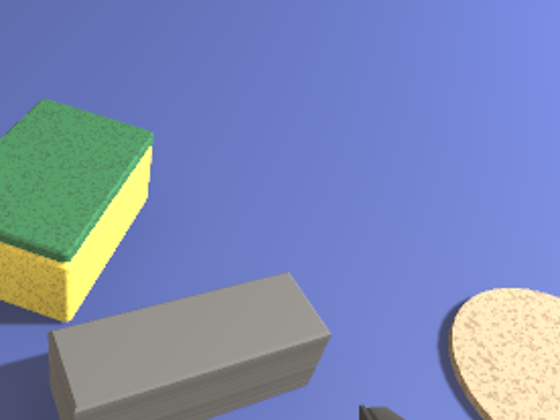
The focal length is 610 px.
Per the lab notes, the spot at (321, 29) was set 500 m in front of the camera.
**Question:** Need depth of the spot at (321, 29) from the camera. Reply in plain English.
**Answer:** 500 m can't be right. It looks like about 495 mm.

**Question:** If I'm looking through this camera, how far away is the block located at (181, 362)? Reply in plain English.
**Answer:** I'd say 194 mm.

